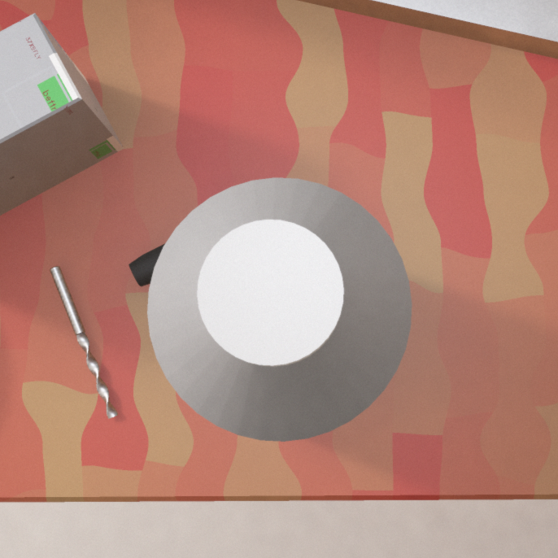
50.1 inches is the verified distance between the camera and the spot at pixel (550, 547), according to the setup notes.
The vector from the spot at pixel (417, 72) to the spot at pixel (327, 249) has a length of 8.6 inches.
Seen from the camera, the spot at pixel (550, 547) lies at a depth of 50.1 inches.
